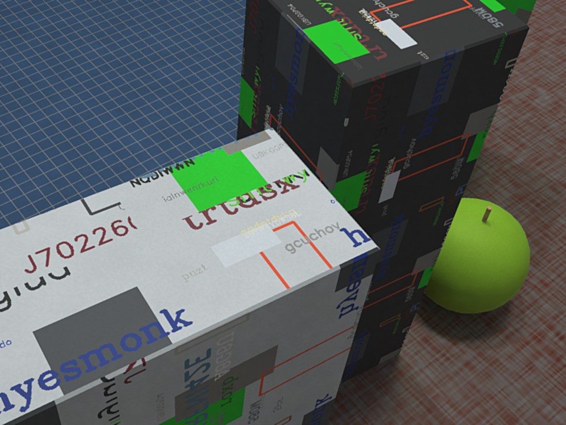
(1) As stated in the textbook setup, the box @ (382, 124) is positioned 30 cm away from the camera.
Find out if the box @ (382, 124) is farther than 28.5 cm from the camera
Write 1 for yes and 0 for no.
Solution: 1
